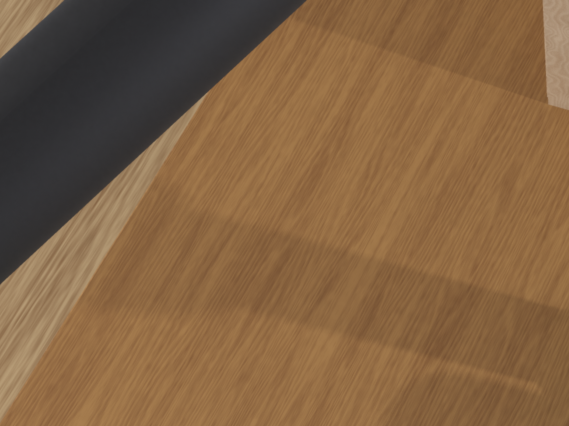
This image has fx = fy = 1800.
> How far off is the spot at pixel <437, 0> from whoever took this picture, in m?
1.421 metres
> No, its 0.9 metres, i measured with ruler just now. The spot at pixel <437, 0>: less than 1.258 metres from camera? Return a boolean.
True
